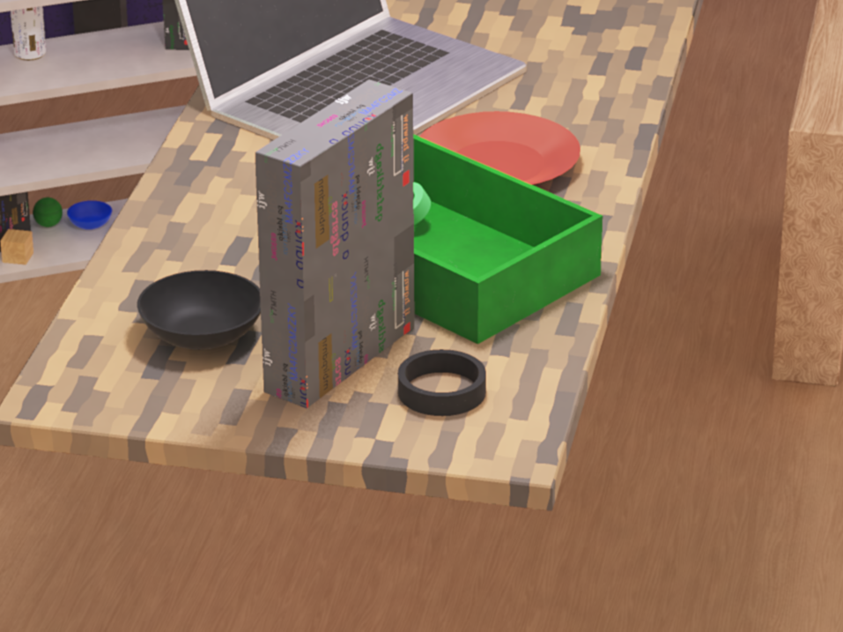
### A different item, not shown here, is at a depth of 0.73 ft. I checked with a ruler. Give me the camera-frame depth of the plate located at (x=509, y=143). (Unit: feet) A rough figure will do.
11 ft

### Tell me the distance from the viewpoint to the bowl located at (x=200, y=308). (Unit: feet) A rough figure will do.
10 ft

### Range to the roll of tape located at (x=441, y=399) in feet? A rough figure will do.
9 ft

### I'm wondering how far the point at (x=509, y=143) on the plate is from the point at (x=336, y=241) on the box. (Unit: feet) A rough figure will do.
2 ft

